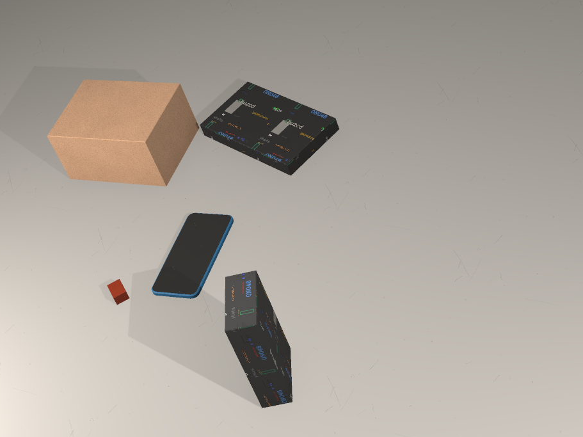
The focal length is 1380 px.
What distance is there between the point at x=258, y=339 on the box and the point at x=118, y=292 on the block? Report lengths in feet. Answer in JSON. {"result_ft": 1.2}
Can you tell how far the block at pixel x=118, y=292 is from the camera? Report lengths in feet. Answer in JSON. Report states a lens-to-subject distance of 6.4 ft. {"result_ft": 6.4}
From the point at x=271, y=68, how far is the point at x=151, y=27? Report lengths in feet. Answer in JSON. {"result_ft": 1}
